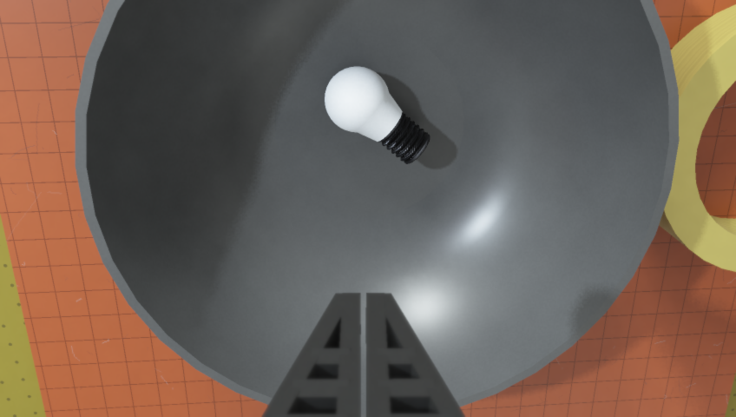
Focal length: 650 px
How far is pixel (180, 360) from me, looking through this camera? 27.8 cm
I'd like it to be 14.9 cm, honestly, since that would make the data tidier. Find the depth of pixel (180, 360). 27.8 cm
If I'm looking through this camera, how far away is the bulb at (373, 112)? 21.9 cm
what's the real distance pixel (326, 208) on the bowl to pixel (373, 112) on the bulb 5 cm
